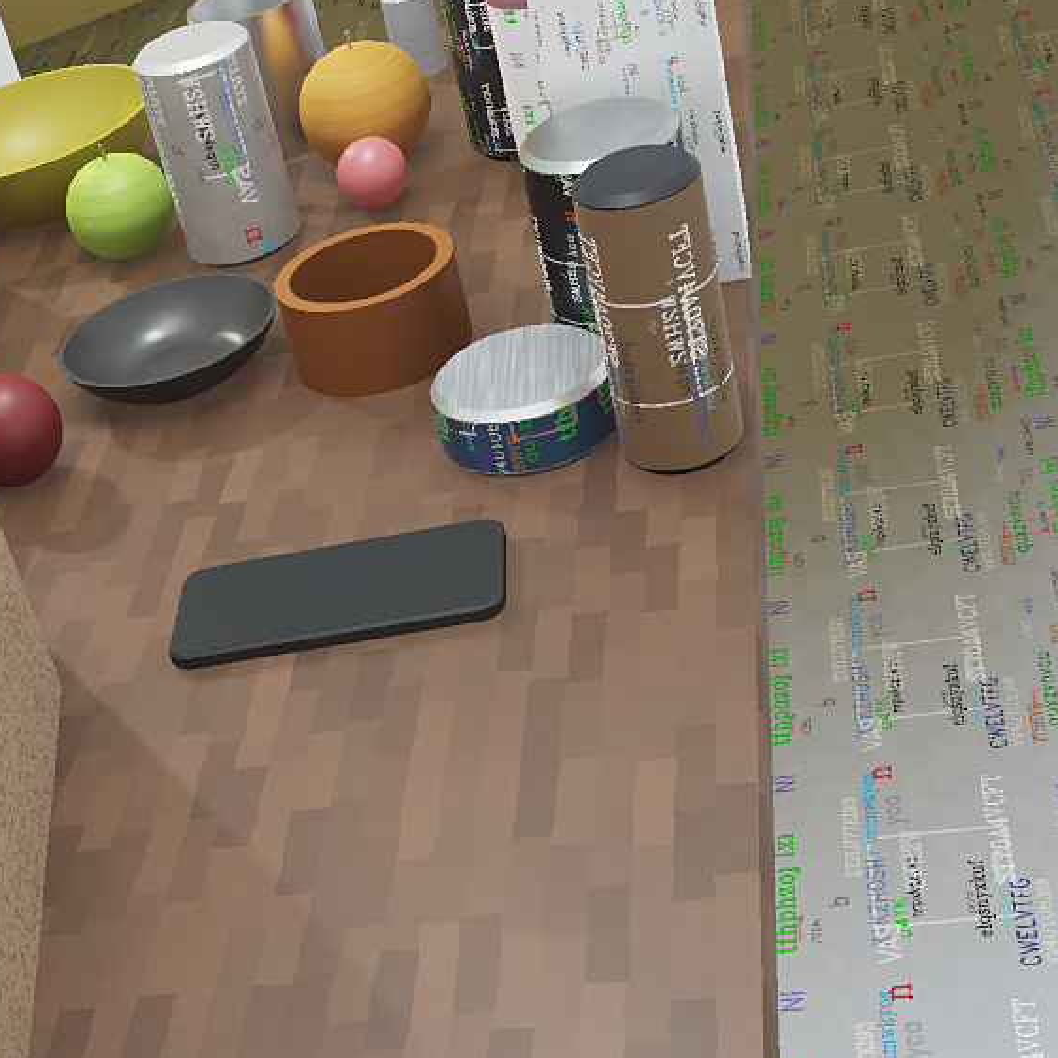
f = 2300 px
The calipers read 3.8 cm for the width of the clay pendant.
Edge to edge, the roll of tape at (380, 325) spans 8.8 cm.
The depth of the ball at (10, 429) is 112.6 cm.
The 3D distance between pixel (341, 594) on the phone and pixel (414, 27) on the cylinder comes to 60.1 cm.
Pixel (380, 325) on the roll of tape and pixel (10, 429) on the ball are 18.7 cm apart.
